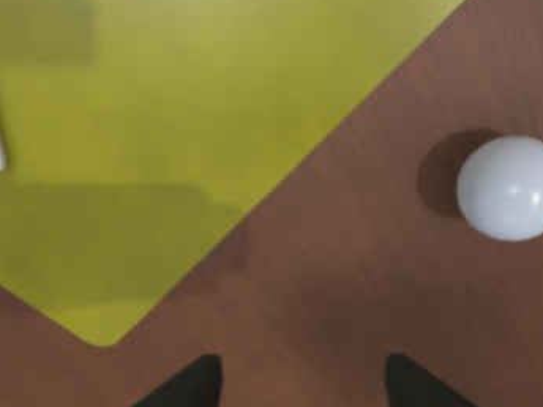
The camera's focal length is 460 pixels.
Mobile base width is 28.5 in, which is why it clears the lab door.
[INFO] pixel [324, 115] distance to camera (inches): 8
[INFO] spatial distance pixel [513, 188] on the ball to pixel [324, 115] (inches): 3.2
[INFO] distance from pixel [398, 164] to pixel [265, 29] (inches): 3.2
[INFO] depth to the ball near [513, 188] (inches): 6.6
